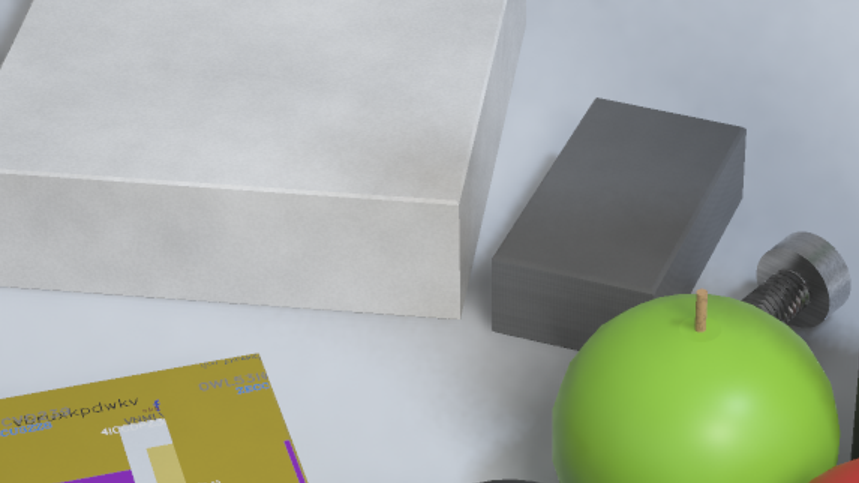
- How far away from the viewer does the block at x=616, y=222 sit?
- 746 millimetres
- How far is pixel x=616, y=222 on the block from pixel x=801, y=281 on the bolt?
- 49 millimetres
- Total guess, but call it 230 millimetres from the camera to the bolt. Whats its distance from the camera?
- 742 millimetres
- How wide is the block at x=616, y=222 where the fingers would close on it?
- 48 millimetres
